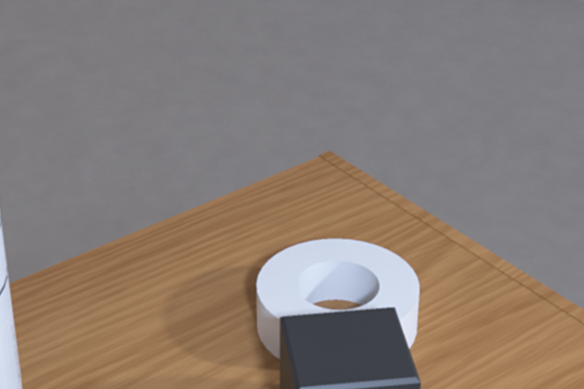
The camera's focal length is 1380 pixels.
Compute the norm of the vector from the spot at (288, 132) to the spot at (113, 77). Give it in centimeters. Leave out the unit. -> 49.2
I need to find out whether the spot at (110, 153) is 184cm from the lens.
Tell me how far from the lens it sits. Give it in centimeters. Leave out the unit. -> 298.8
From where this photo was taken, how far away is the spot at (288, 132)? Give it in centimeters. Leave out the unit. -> 307
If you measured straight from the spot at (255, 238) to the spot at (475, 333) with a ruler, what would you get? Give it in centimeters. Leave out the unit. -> 10.8
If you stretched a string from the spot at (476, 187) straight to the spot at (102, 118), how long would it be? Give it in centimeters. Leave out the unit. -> 86.5
